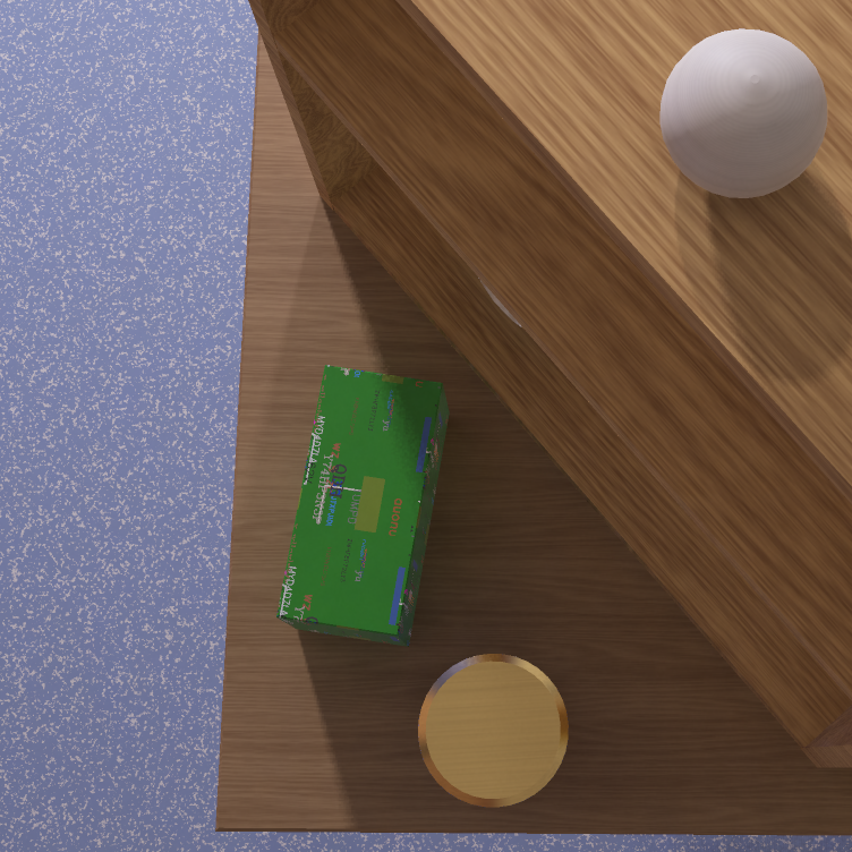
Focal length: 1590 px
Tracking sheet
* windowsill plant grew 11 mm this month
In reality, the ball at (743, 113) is 46 mm wide.
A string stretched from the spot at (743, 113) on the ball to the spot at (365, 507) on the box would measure 450 mm.
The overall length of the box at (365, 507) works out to 140 mm.
